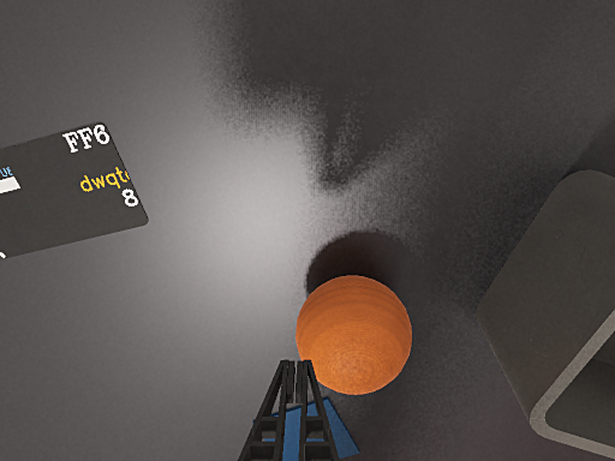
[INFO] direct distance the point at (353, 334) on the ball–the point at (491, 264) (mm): 91
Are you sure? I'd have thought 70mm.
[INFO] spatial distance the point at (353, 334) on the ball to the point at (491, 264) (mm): 91
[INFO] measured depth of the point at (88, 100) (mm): 203
